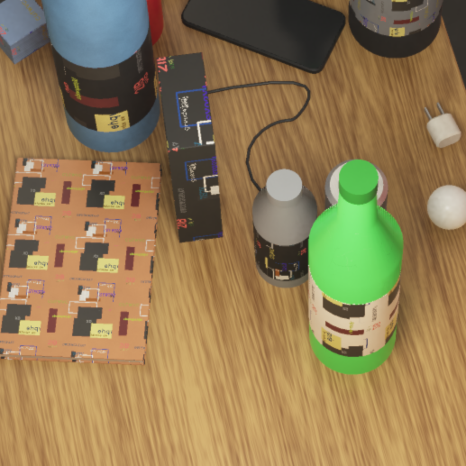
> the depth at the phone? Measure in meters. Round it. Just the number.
2
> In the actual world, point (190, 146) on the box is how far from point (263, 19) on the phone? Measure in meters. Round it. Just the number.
0.3
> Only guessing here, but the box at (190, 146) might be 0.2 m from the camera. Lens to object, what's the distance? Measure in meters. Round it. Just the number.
1.8
